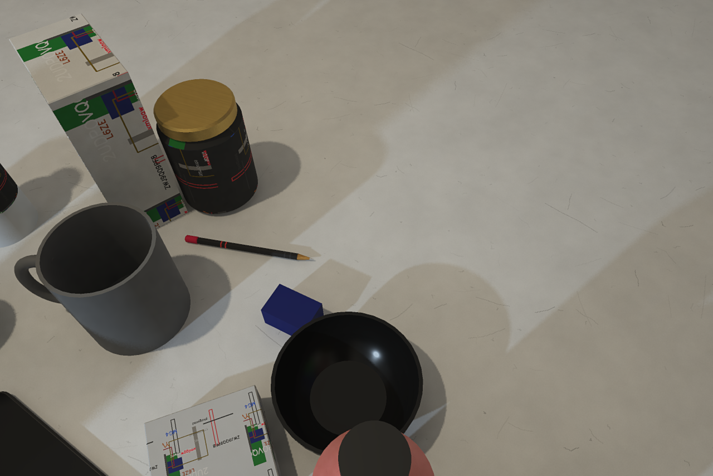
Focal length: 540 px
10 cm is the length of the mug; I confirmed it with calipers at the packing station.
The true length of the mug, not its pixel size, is 10 cm.
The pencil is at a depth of 40 cm.
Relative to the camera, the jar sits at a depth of 36 cm.
